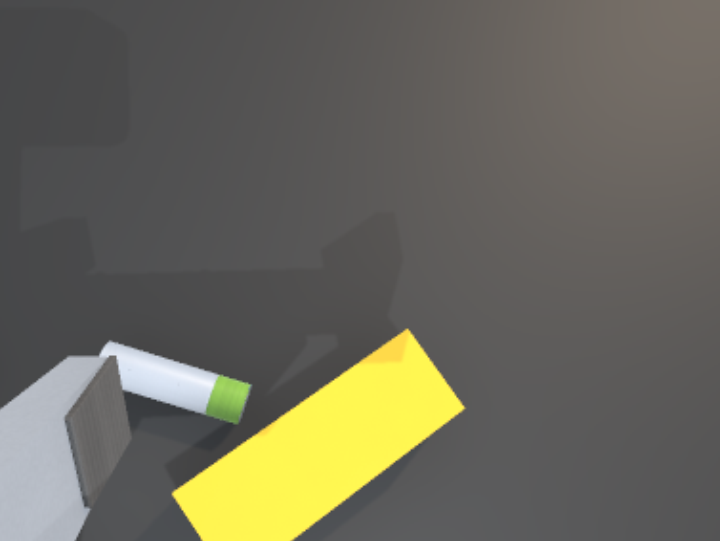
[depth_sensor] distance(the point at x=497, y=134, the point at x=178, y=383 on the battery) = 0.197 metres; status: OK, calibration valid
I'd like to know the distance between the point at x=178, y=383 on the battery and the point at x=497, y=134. According to the information above, 0.197 metres.
